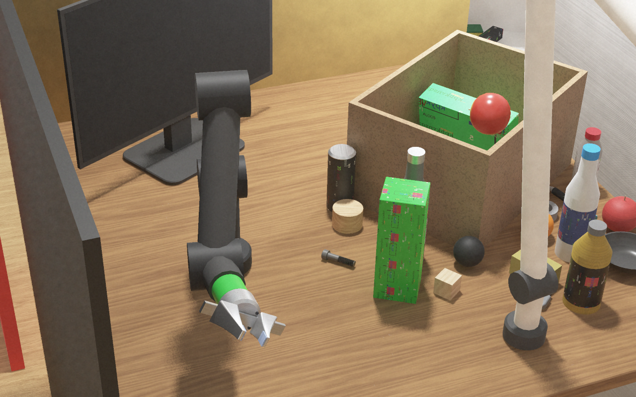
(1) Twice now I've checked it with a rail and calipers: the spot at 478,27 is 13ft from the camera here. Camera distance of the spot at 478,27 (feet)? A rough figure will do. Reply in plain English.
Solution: Seen from the camera, the spot at 478,27 lies at a depth of 13ft.
